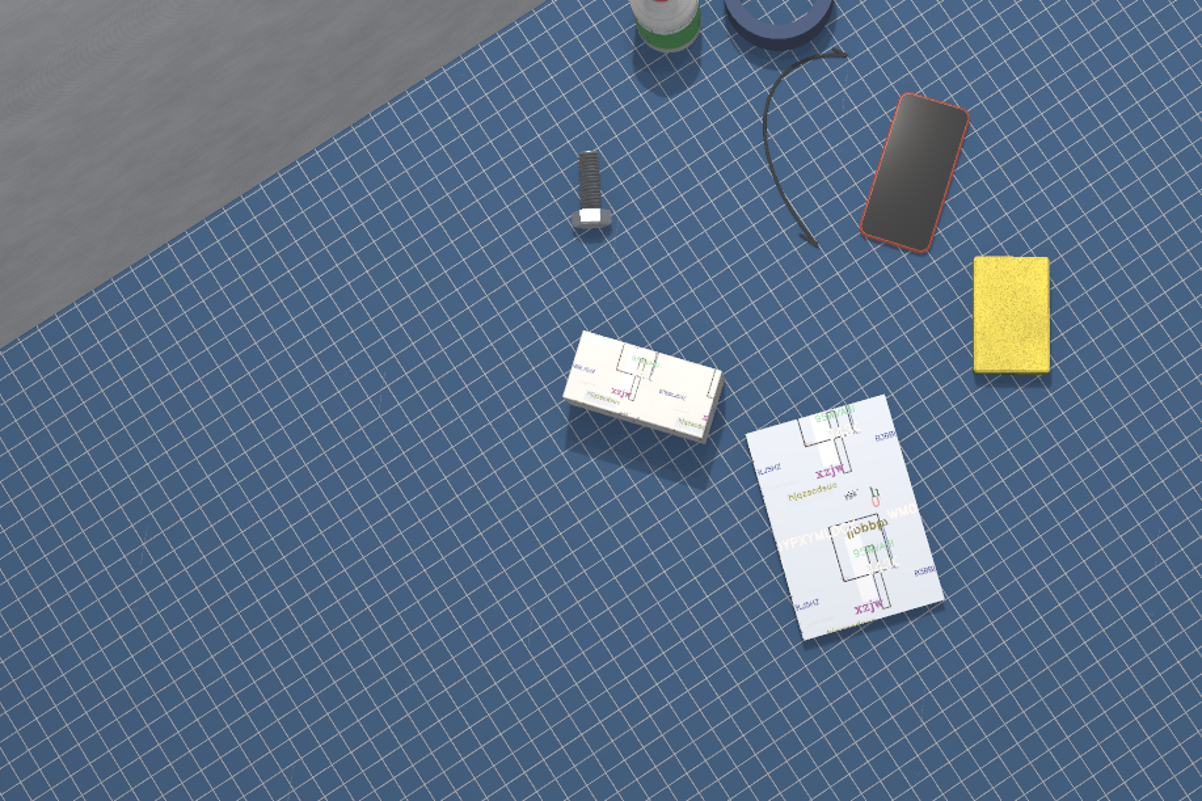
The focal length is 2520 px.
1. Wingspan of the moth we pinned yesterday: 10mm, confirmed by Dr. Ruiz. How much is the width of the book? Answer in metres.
0.13 m
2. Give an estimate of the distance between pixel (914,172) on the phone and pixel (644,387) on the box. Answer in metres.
0.32 m
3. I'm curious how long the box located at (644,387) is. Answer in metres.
0.13 m
